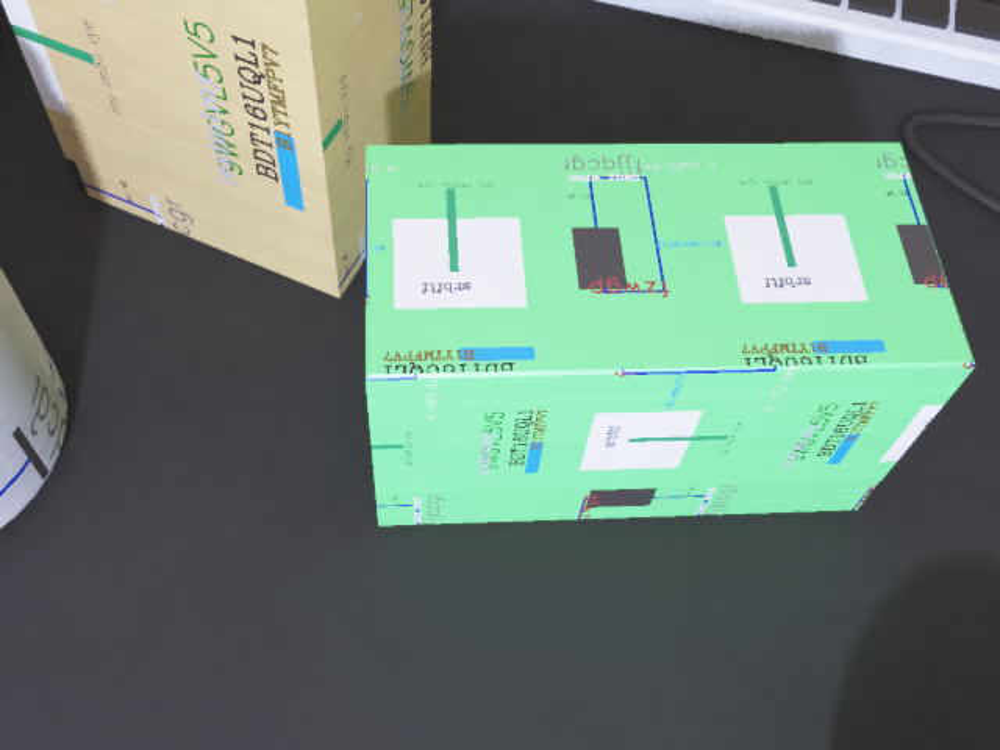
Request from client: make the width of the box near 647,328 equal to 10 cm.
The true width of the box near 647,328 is 13 cm.
